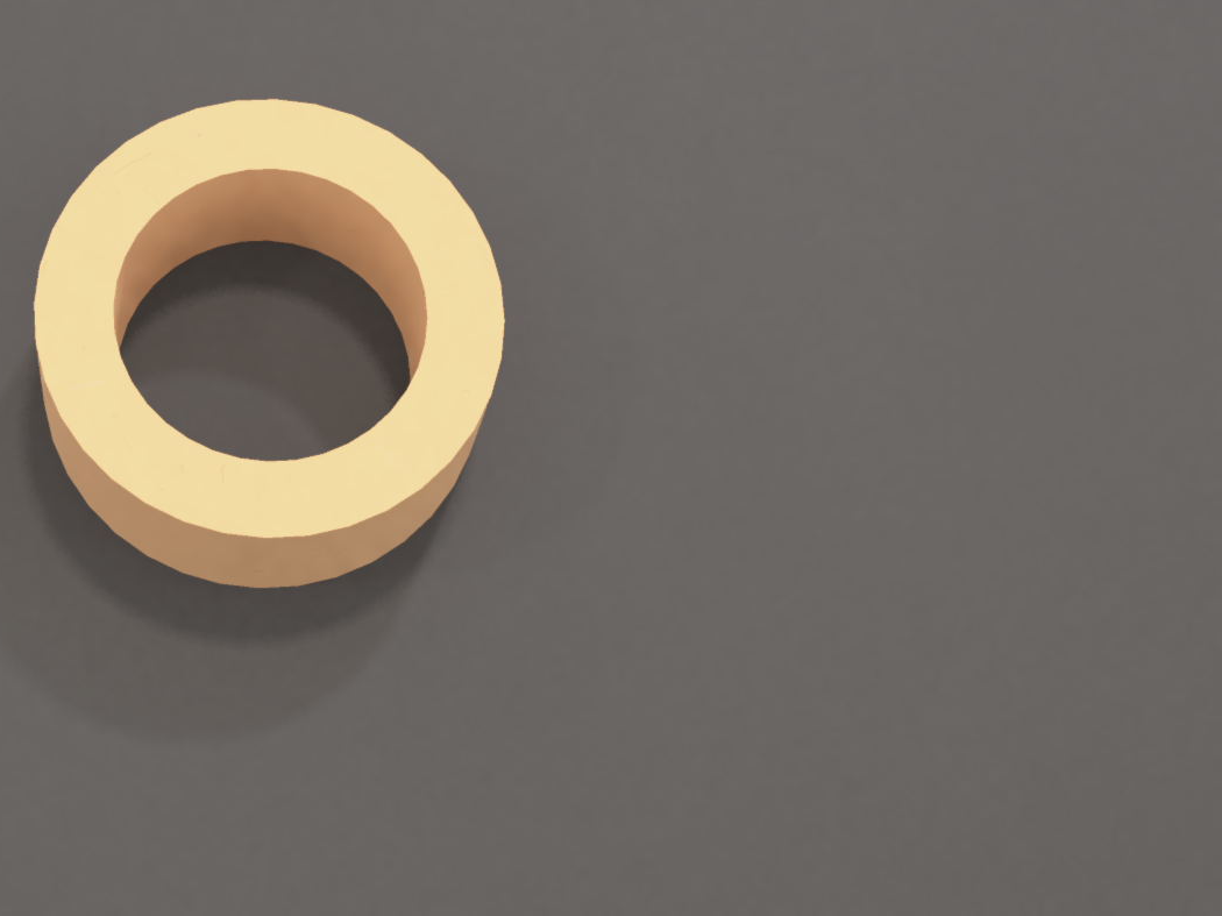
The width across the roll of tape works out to 47 millimetres.
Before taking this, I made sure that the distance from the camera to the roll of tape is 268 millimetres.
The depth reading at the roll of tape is 268 millimetres.
